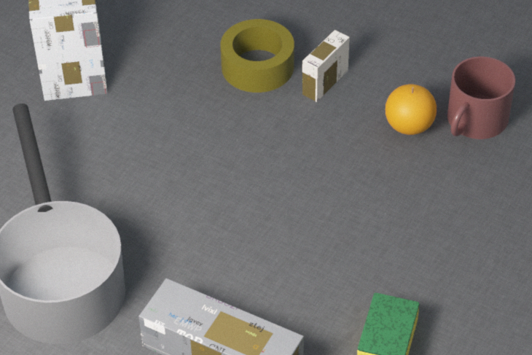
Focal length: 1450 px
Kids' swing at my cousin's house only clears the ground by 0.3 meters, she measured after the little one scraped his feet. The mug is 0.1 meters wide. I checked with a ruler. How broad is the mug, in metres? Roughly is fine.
0.1
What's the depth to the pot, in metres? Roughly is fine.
2.2
